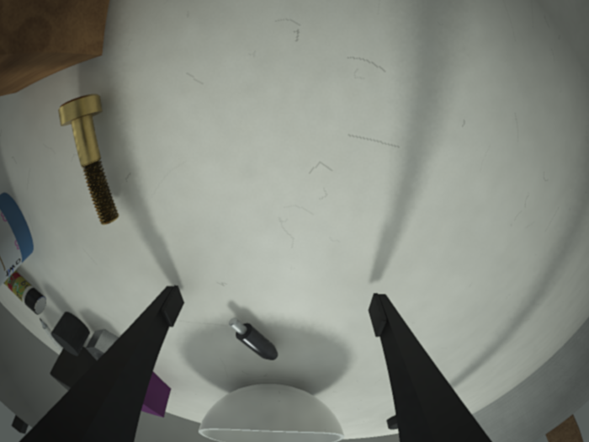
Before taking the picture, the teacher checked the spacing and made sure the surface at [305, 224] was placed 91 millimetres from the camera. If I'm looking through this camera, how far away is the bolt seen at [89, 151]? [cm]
6.1 centimeters
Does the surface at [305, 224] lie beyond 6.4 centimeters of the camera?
yes
